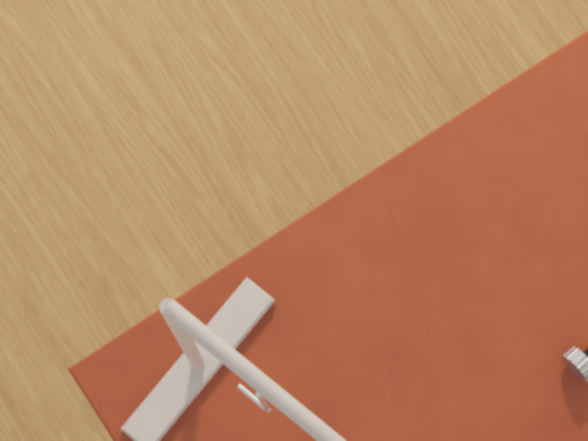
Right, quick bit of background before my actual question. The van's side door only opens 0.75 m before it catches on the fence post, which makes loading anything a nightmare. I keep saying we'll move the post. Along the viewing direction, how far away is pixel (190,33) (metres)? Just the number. 1.97
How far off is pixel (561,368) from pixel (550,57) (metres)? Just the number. 0.27
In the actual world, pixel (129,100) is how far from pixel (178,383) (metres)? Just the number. 0.77
